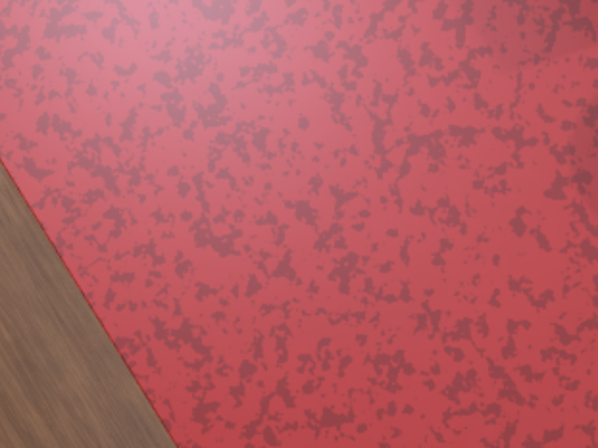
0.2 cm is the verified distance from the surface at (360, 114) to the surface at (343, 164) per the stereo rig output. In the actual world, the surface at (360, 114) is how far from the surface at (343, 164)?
0.2 cm can't be right. It looks like about 2.6 cm.

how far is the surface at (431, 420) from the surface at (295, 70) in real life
~18 cm.

